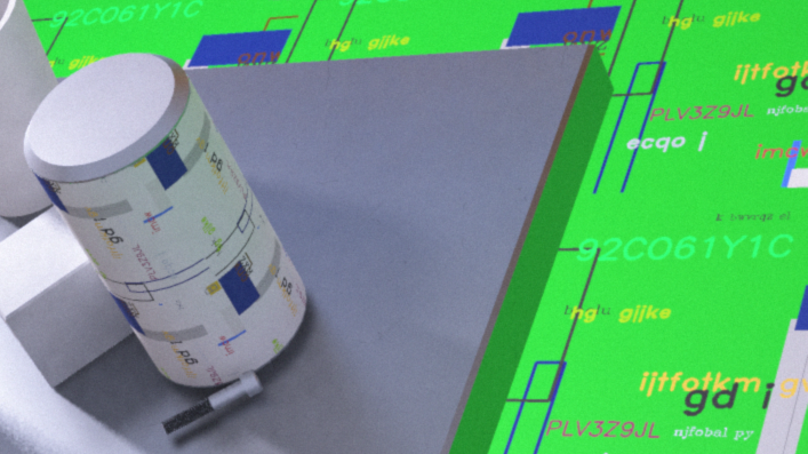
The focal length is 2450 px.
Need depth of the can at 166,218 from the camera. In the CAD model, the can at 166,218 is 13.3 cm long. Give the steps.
True size ≈ 13.3 cm (from the question)
Edge pixels: (77, 71), (264, 366)
Size in the image = √((264 − 77)² + (366 − 71)²) = 349 px
Distance from the camera = focal length × true size ÷ size in the image = 2450 × 13.3 ÷ 349 = 93.4 cm
